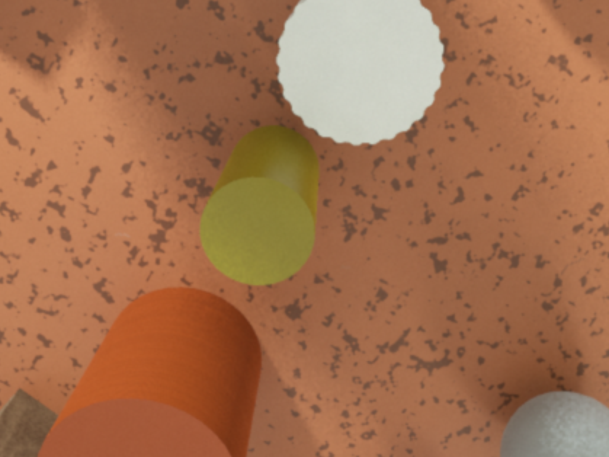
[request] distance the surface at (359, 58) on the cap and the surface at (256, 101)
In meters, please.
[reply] 0.038 m
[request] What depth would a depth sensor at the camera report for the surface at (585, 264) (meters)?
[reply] 0.232 m
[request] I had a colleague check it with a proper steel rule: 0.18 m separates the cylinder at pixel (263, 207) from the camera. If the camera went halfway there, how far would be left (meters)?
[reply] 0.09 m
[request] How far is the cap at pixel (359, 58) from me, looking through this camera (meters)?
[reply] 0.2 m
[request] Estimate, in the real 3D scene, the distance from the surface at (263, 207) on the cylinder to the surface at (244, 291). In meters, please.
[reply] 0.073 m
